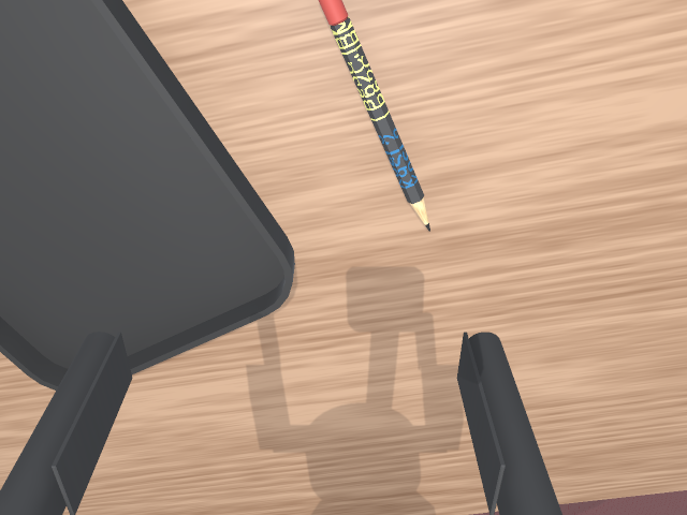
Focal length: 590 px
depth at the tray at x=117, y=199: 0.306 m
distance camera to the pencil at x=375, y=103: 0.272 m
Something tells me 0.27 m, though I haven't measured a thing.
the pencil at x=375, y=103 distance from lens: 0.272 m
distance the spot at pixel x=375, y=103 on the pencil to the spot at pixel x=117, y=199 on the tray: 0.141 m
